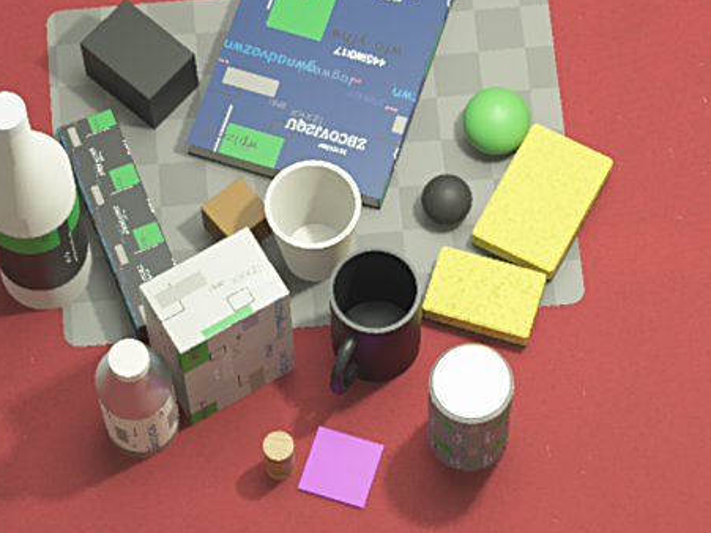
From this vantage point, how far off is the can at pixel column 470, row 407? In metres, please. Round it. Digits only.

2.4

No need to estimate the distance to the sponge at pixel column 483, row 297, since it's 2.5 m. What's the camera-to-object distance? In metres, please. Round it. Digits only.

2.5

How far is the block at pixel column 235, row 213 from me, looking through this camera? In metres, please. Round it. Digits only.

2.5

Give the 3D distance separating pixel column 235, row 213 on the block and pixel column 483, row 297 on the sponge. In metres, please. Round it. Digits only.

0.2

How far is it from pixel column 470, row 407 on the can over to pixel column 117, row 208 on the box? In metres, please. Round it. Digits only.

0.4

